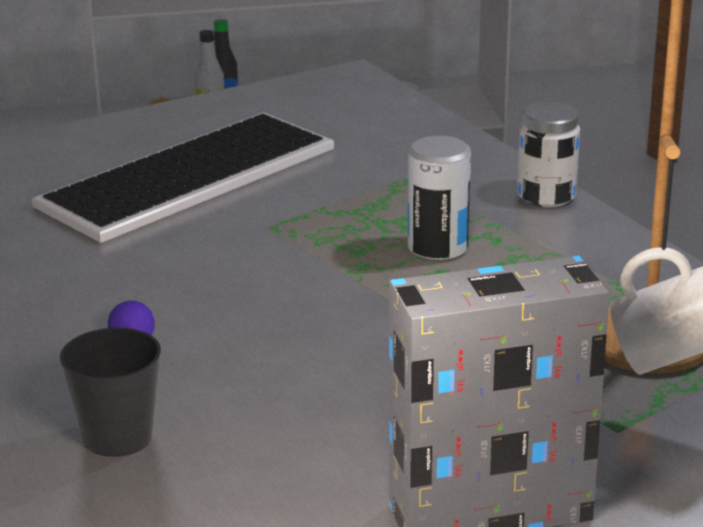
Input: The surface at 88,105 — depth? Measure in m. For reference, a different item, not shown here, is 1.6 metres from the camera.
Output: 4.35 metres
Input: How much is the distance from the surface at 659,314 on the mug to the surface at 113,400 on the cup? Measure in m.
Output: 0.47 metres
